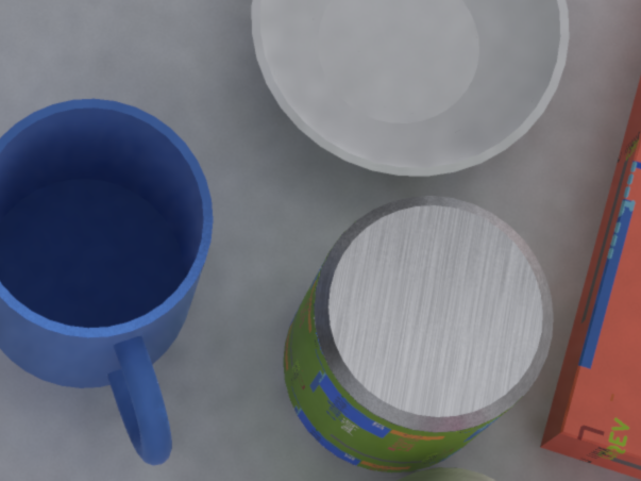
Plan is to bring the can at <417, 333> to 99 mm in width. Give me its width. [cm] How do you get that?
Distance from the camera ≈ 82.3 cm
Edge pixels: (330, 250), (497, 417)
Size in pixels = √((497 - 330)² + (417 - 250)²) = 236 px
Focal length ≈ 2670 px
True size = distance from the camera × size in pixels / focal length = 82.3 × 236 / 2670 = 7.3 cm
